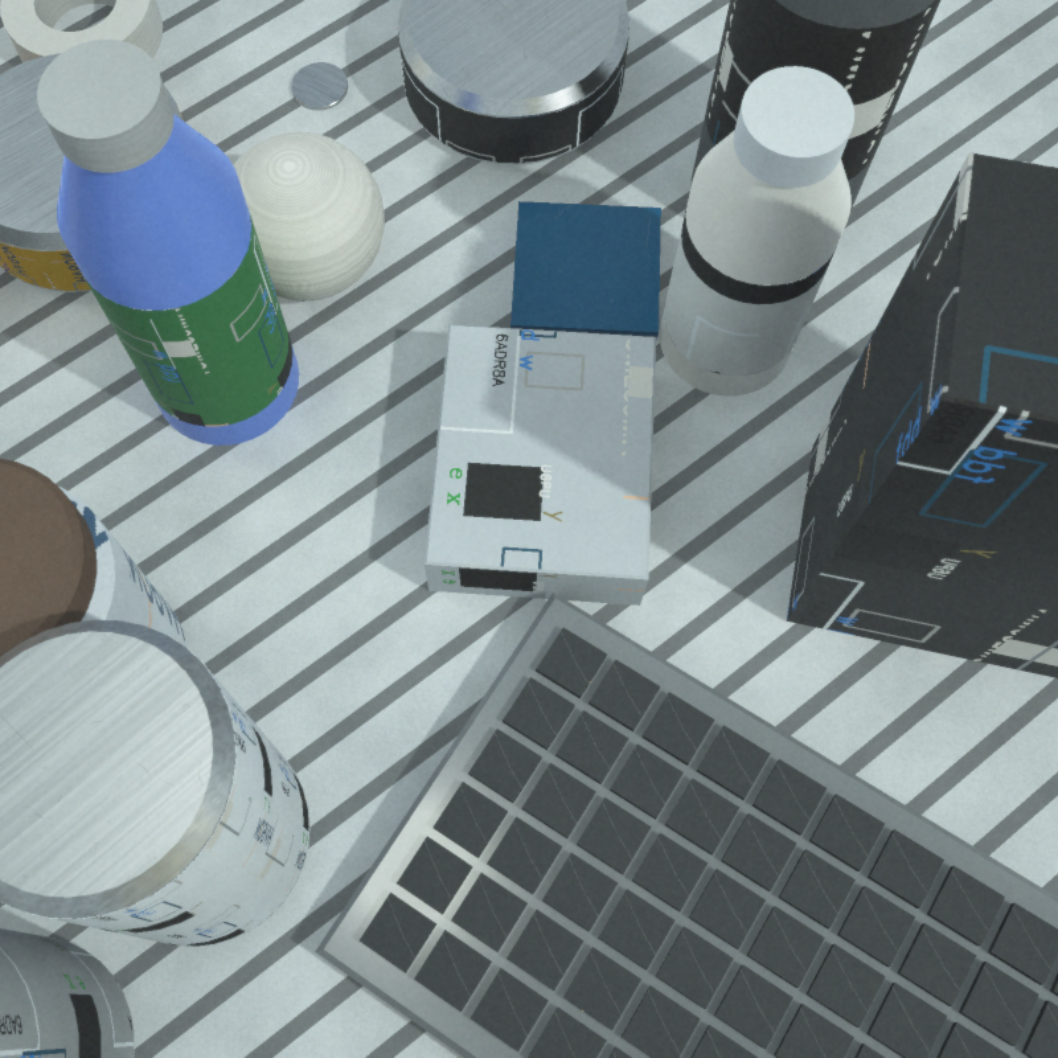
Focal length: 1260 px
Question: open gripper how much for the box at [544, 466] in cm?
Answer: 6.9 centimetres

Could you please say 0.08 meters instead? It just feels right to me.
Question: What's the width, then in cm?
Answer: 6.9 centimetres

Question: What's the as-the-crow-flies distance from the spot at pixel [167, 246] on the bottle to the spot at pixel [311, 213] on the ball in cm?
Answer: 8.5 centimetres

